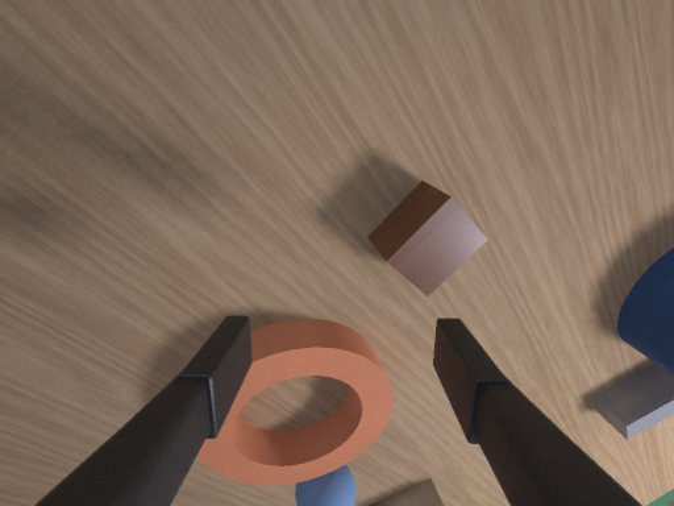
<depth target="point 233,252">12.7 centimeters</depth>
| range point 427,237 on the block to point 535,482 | 8.1 centimeters |
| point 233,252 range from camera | 12.7 centimeters |
